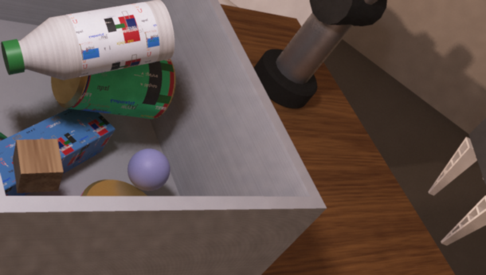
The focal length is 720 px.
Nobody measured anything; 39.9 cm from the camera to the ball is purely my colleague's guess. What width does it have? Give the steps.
Depth ≈ 71.9 cm
Edge pixels: (127, 169), (169, 169)
Apparent size = 169 − 127 = 42 px
True size = depth × apparent size ÷ focal length = 71.9 × 42 ÷ 720 = 4.2 cm
